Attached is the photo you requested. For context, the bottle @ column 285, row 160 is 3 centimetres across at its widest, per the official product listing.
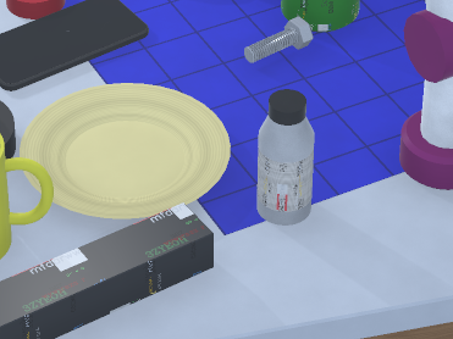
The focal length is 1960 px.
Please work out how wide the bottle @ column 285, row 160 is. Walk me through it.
Actual span ≈ 3.0 cm, as given
Answer: 3.0 cm
